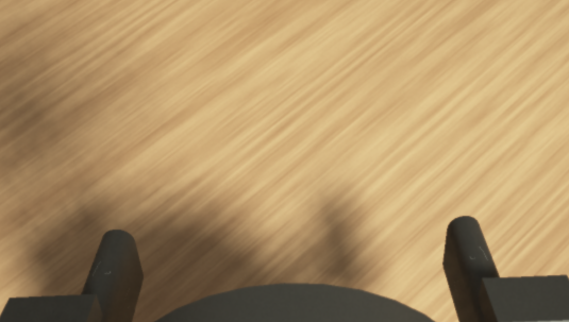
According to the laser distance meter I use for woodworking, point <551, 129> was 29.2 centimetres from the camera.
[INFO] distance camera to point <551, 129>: 29.2 centimetres.
